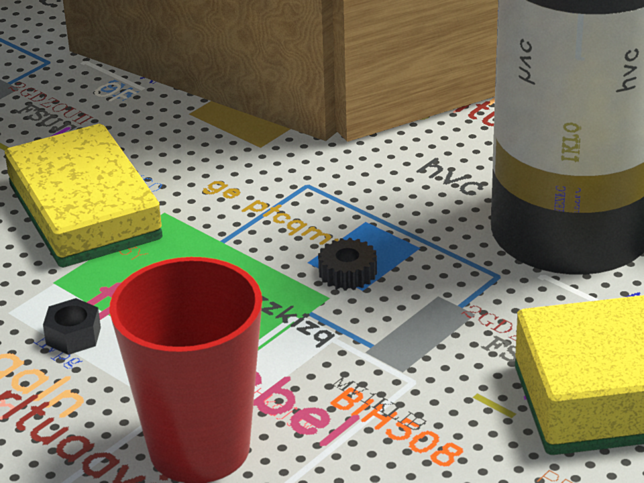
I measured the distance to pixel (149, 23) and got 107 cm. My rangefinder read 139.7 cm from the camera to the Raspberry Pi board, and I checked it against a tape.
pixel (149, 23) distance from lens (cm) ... 107
